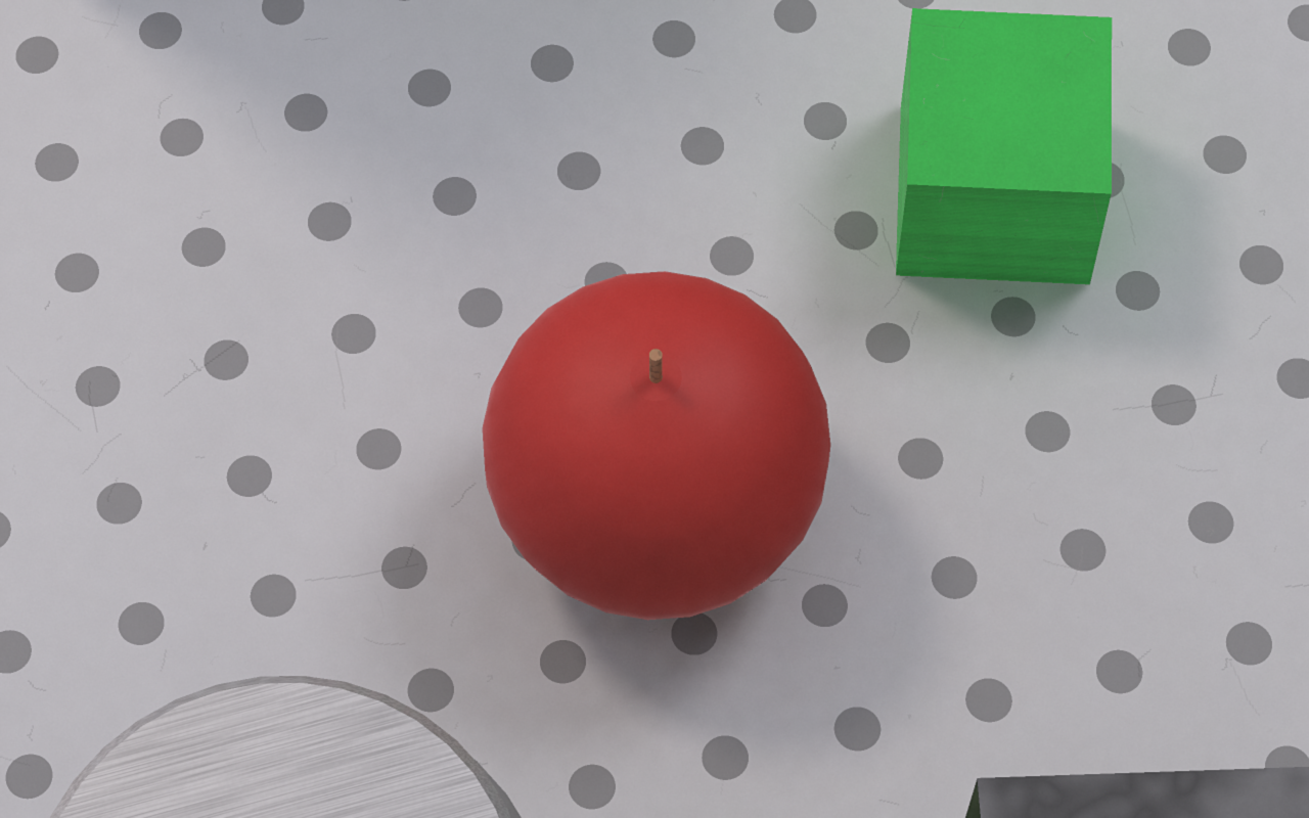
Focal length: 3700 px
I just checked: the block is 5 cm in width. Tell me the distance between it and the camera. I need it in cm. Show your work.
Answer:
True size = 5.0 cm (as stated)
Edge pixels: (900, 141), (1110, 151)
Size in the image = √((1110 − 900)² + (151 − 141)²) = 210 px
Depth = focal length × true size ÷ size in the image = 3700 × 5.0 ÷ 210 = 88.1 cm
